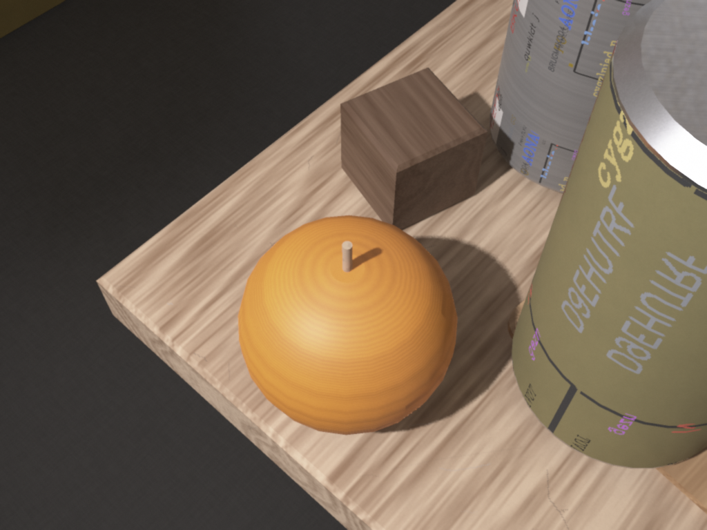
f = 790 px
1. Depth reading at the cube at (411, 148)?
approx. 10 inches
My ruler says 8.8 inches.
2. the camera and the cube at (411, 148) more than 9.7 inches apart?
no
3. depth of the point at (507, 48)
approx. 9.3 inches
